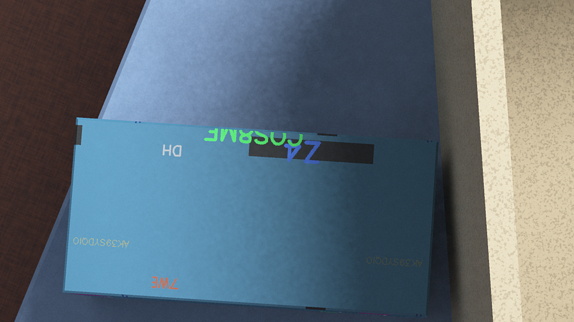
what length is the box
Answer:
0.132 m
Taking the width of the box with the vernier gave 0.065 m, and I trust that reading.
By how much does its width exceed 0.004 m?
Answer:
0.061 m
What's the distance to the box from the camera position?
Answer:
0.718 m
